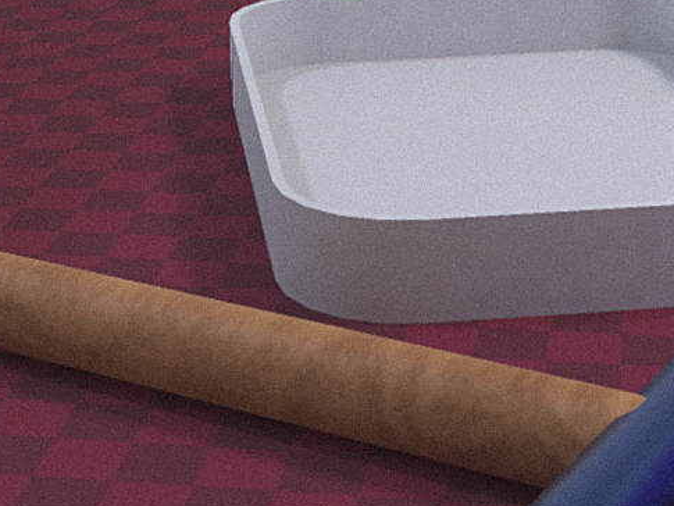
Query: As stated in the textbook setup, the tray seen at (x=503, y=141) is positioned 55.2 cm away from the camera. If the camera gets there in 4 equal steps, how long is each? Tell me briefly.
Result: That comes to 13.8 cm.
